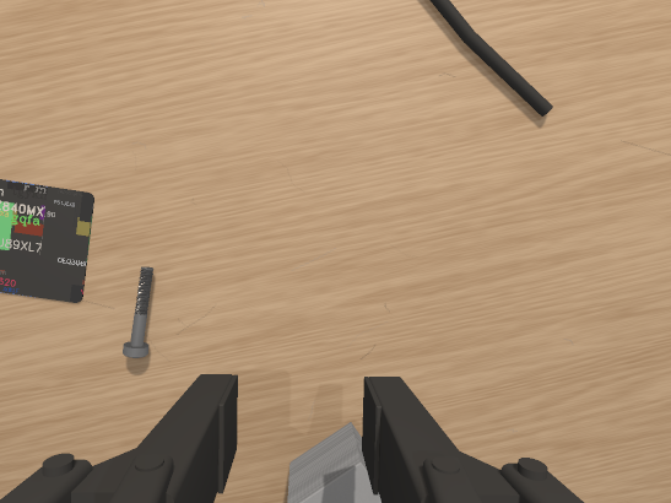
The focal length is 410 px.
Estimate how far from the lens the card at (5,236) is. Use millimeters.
It's roughly 189 millimeters from the lens.

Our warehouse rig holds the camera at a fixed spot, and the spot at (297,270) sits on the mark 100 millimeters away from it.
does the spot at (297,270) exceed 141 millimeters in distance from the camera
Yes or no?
no

